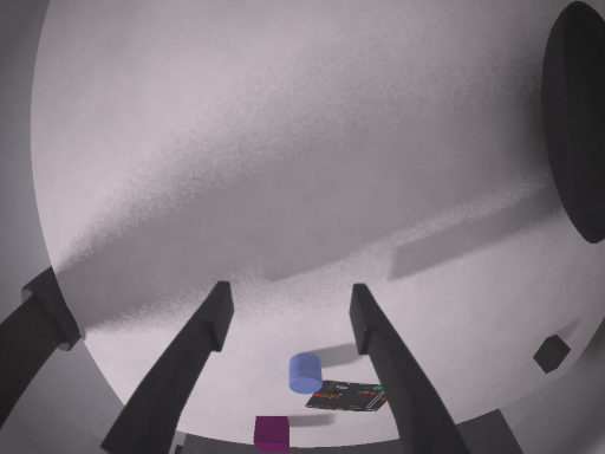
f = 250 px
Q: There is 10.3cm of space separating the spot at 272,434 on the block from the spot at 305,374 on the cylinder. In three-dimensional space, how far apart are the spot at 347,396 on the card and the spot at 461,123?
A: 21.4cm
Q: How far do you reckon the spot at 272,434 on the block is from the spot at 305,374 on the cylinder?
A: 10.3cm
